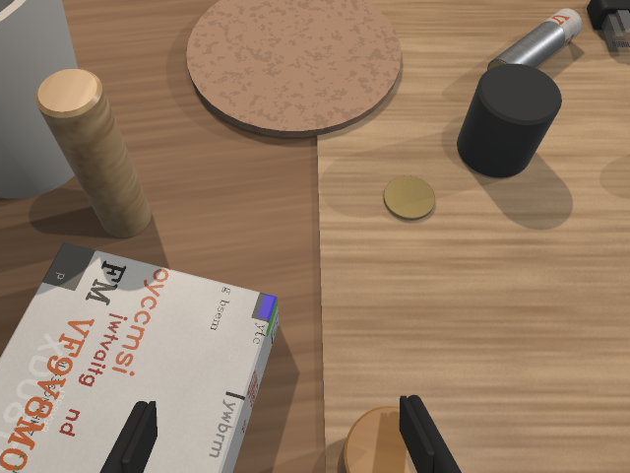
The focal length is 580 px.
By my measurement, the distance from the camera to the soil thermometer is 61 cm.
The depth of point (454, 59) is 27 cm.
